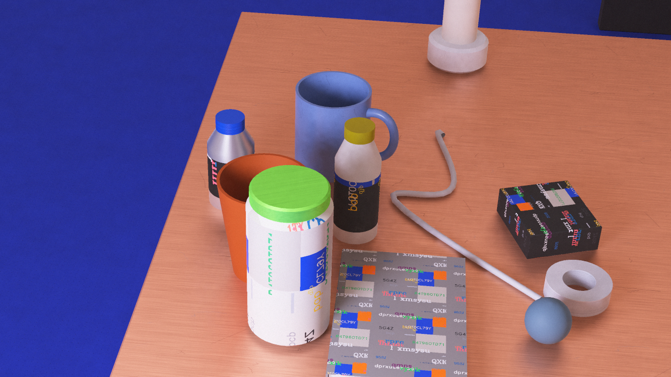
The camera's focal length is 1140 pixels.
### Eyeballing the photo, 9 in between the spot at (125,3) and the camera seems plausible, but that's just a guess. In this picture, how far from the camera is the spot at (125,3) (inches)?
About 126.8 in.

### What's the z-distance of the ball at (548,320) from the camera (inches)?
40 in.

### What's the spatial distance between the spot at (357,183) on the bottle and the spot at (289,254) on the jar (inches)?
Approximately 6.9 in.

